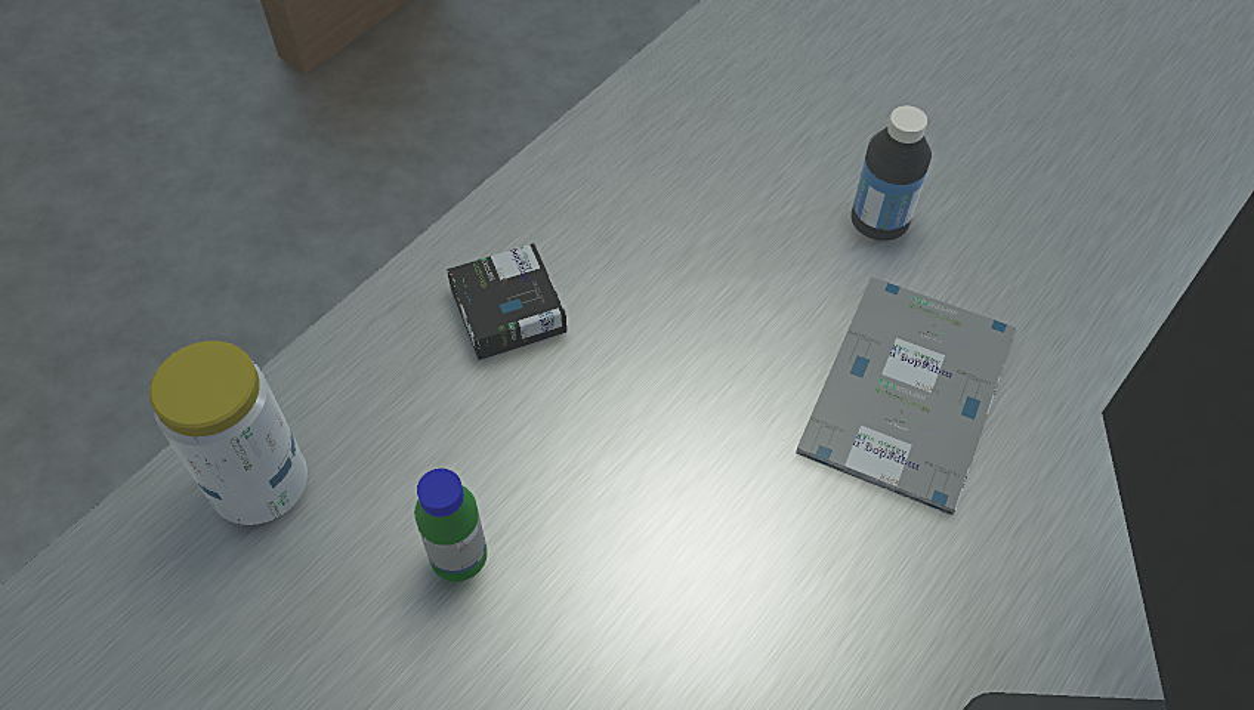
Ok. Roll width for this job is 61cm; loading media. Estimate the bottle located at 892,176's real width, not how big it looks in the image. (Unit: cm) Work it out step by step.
Distance: about 95.9 cm
Edges: (864, 164), (923, 182)
Size in pixels = sqrt((923 - 864)^2 + (182 - 164)^2) = 62 px
Focal length: about 1130 px
Real size = distance * size in pixels / focal length = 95.9 * 62 / 1130 = 5.3 cm
